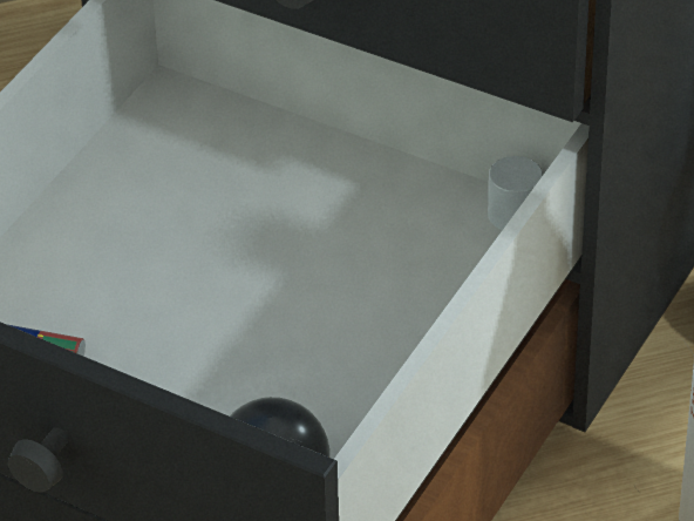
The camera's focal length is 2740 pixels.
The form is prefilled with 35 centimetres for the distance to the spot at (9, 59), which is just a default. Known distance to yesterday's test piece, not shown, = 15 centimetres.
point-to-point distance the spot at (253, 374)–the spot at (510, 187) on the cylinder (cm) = 18
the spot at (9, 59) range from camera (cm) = 181
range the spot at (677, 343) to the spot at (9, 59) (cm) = 49
